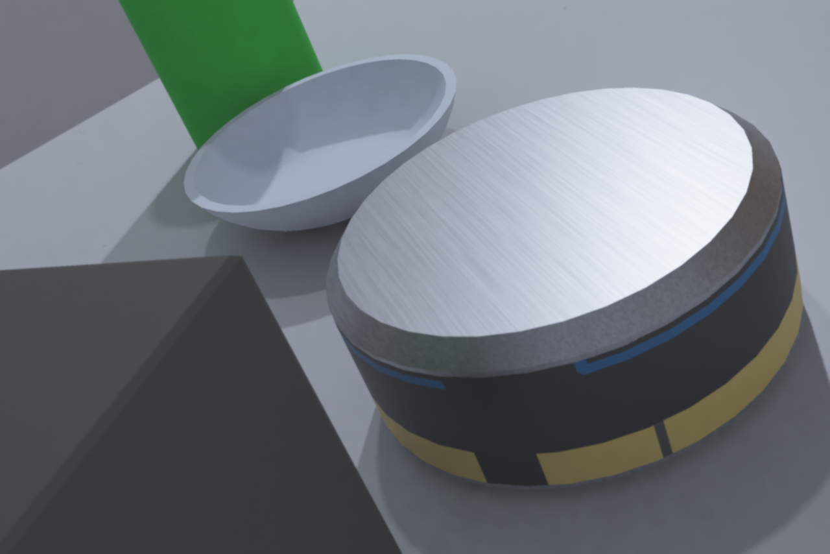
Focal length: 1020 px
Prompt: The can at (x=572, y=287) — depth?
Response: 16 centimetres

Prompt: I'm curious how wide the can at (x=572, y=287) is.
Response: 7.8 centimetres

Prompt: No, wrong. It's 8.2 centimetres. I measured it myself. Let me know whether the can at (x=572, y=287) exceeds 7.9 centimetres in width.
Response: yes

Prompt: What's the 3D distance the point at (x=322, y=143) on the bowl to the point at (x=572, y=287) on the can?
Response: 17.8 centimetres

